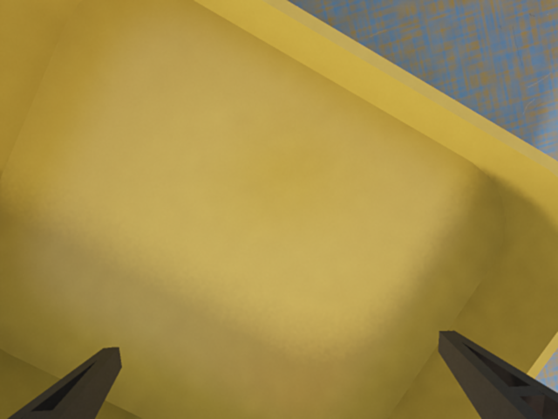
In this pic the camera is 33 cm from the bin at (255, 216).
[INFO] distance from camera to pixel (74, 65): 31 cm
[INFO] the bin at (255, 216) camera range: 33 cm
